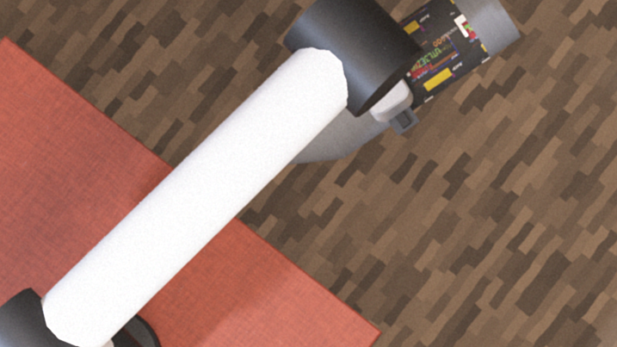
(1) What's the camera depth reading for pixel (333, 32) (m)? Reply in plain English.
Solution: The camera is separated from pixel (333, 32) by 2.47 m.
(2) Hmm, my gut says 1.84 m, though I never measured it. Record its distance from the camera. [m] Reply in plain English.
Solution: Along the camera's viewing axis, pixel (333, 32) is 2.47 m out.
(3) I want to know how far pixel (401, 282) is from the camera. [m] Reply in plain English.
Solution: The depth of pixel (401, 282) is 3.75 m.
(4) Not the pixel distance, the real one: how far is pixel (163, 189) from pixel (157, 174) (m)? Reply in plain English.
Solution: The segment joining pixel (163, 189) and pixel (157, 174) has a length of 0.44 m.
